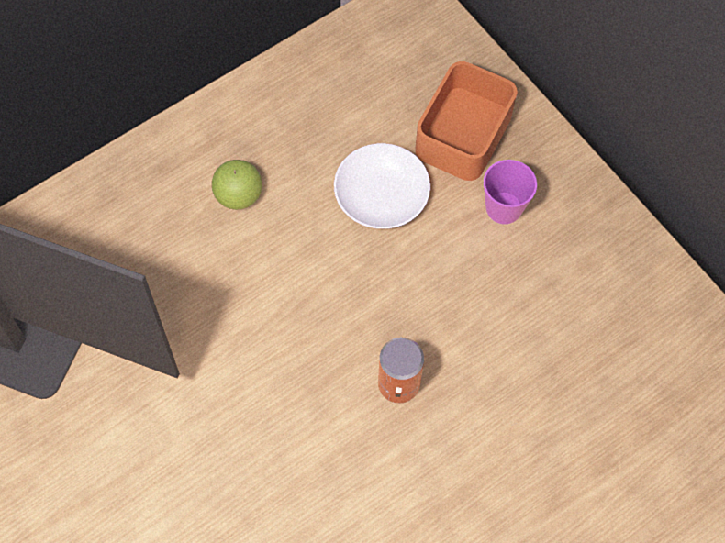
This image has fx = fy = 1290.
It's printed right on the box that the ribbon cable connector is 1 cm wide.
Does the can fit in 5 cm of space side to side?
no
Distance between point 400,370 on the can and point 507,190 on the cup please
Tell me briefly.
Close to 42 cm.
